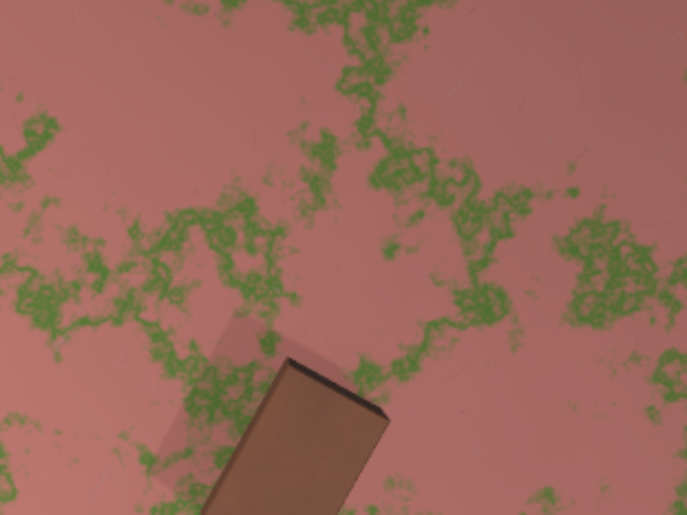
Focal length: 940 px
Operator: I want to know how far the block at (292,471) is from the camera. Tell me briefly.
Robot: Roughly 33.9cm.
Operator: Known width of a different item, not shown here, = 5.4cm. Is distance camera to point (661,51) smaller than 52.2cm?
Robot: Yes
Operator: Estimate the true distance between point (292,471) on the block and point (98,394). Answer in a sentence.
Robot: That's roughly 8.5cm.
